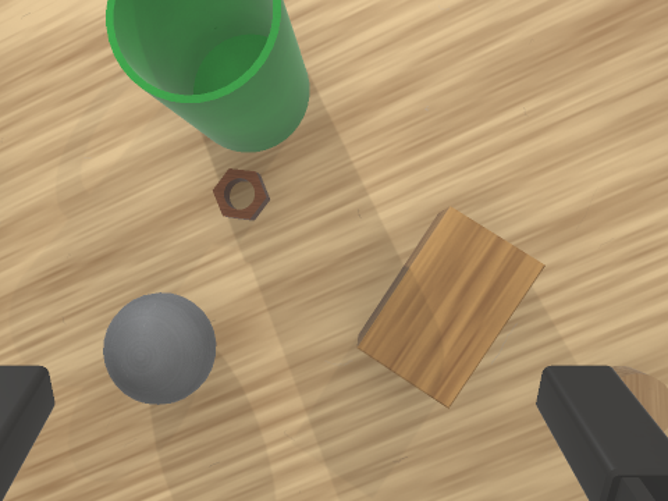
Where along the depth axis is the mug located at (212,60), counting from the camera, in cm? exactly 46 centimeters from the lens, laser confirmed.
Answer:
In camera coordinates, the mug located at (212,60) has a depth of 46 centimeters.
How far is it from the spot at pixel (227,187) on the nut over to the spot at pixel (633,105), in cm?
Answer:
A straight line from the spot at pixel (227,187) on the nut to the spot at pixel (633,105) would be 29 centimeters long.
